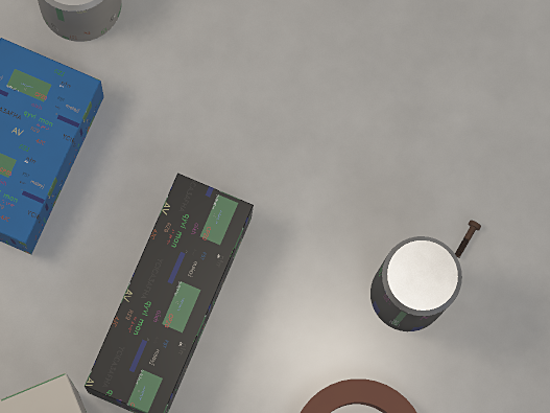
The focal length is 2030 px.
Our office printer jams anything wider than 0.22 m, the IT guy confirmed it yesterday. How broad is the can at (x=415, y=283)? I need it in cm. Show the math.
Distance ≈ 166.8 cm
Edge pixels: (387, 256), (443, 311)
Size in pixels = √((443 − 387)² + (311 − 256)²) = 78 px
True size = distance × size in pixels ÷ focal length = 166.8 × 78 ÷ 2030 = 6.4 cm
